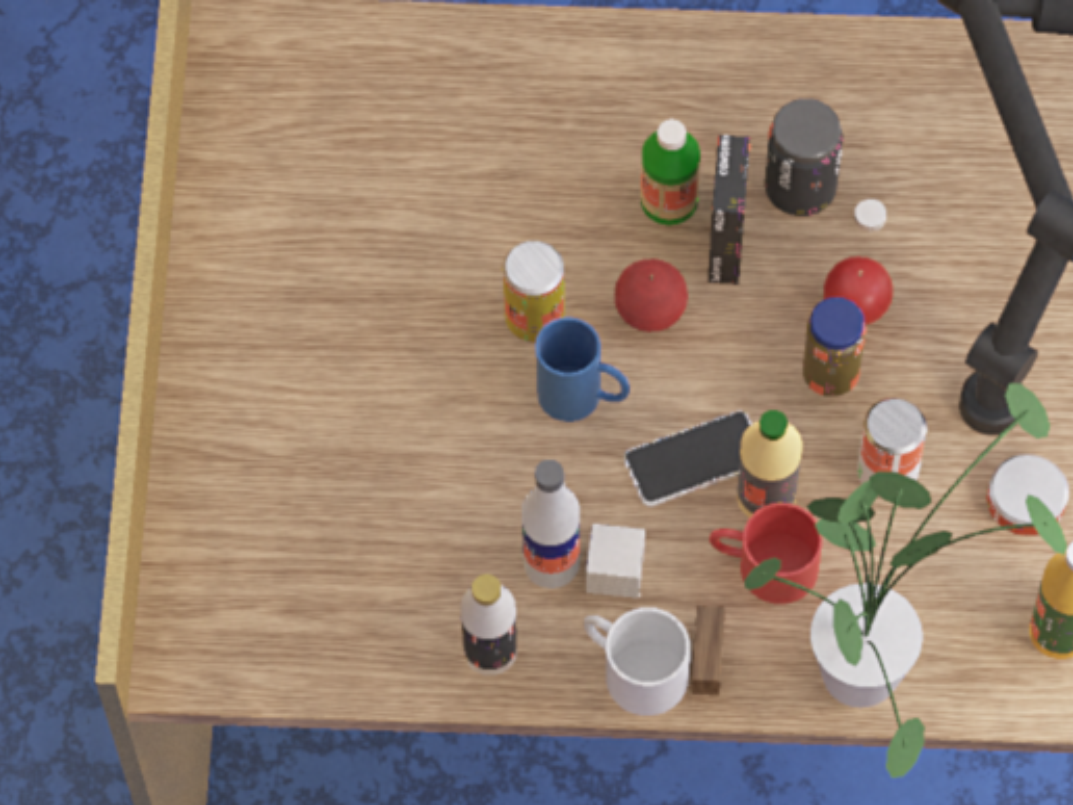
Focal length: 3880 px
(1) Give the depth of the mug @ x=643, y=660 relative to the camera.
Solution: Somewhere near 13.5 feet.
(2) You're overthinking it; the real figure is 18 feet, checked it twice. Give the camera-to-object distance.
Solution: The stated value is 18 feet.
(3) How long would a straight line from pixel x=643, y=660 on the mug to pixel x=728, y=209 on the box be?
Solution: Straight line: 2.1 feet.
